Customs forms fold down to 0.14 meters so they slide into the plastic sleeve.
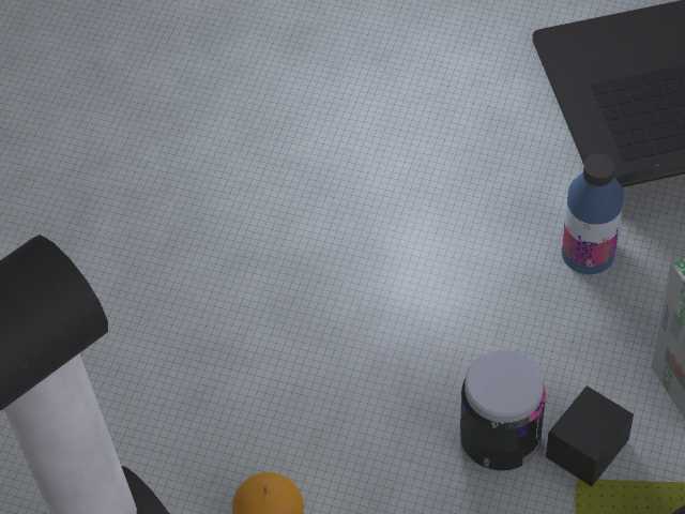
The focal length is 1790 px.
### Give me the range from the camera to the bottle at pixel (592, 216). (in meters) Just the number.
1.74

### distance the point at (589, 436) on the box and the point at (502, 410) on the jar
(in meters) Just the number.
0.1

